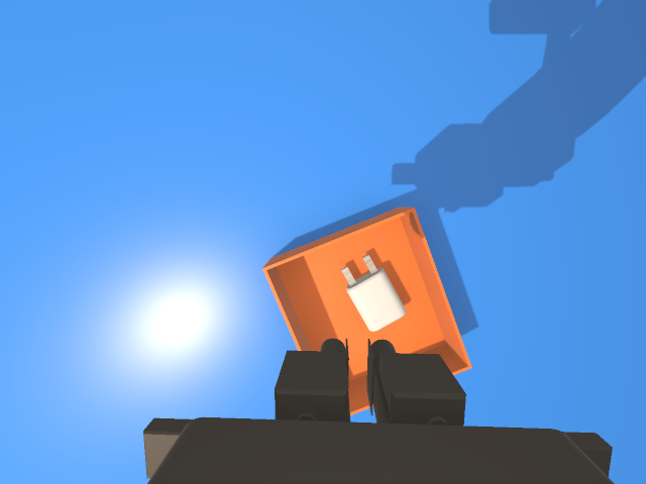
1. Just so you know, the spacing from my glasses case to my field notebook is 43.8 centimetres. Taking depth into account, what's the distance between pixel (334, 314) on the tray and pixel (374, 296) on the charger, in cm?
4.6 centimetres.
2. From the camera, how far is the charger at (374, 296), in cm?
27.3 centimetres.
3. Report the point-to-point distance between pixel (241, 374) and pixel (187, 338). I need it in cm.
6.3 centimetres.
